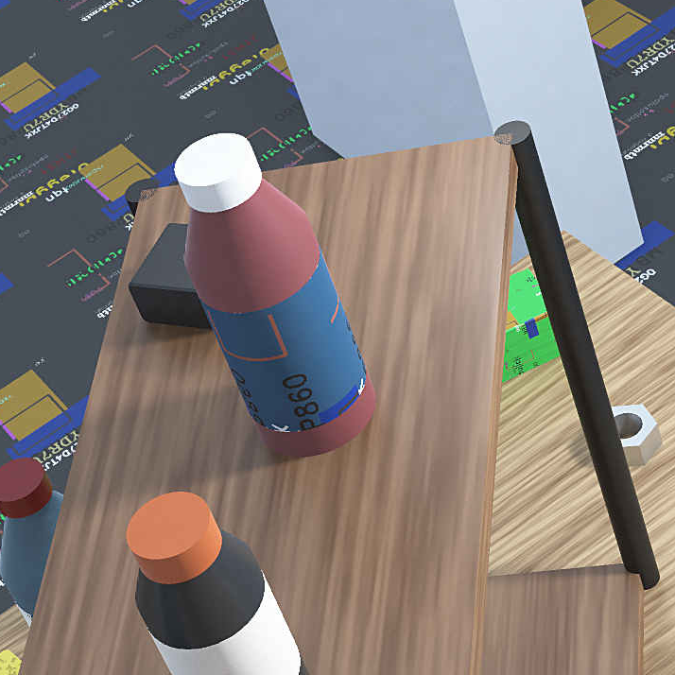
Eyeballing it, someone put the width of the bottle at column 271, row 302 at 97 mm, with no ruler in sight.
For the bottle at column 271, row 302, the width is 49 mm.
